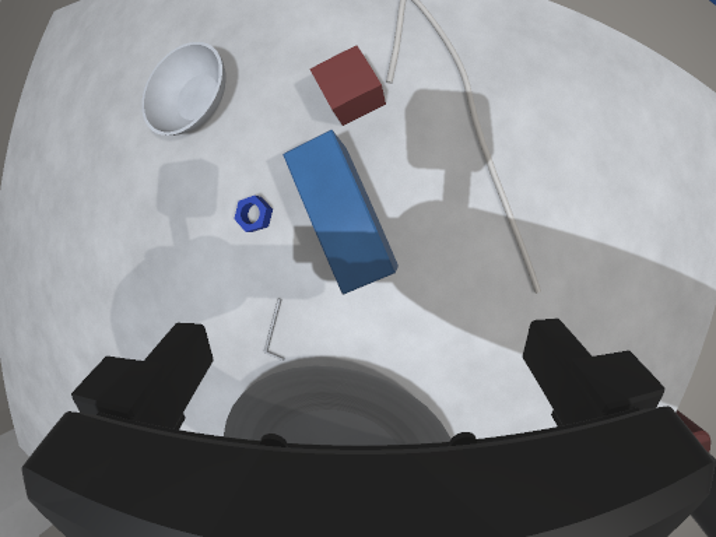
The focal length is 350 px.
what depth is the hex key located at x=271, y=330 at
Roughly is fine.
27 centimetres from the camera.

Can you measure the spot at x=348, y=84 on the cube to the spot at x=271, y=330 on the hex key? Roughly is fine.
It's about 20 centimetres.

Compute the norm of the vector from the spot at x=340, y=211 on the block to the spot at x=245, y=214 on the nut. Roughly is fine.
Somewhere around 10 centimetres.

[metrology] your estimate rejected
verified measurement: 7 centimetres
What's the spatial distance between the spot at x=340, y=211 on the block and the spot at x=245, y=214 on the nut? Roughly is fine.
Straight line: 7 centimetres.

